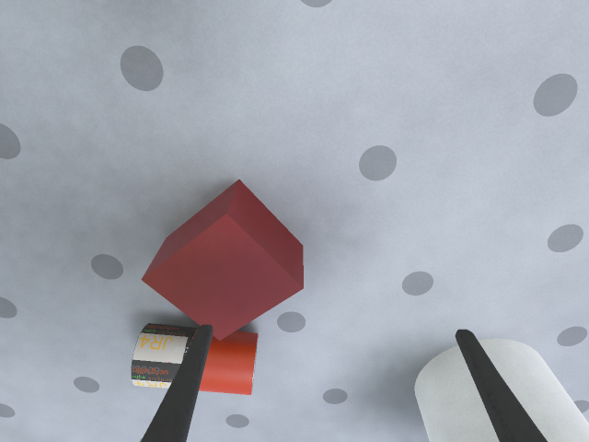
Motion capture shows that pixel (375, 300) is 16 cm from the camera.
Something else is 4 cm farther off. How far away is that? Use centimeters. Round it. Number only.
20
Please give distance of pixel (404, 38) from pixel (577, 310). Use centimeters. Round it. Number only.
14
